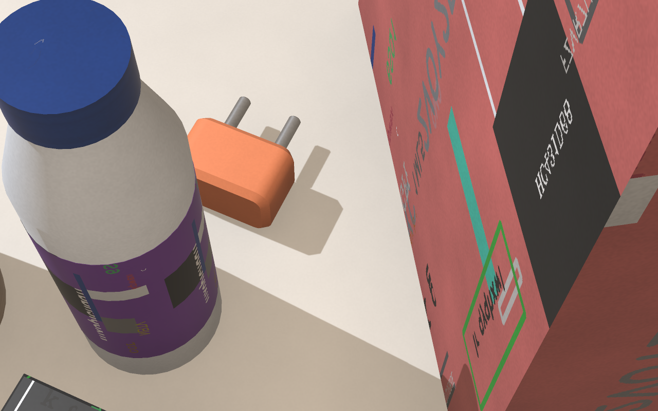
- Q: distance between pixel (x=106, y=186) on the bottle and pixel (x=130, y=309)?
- About 5.5 centimeters
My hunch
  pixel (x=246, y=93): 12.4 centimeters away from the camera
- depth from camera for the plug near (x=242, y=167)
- About 32.1 centimeters
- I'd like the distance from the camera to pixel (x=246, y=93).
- About 36.3 centimeters
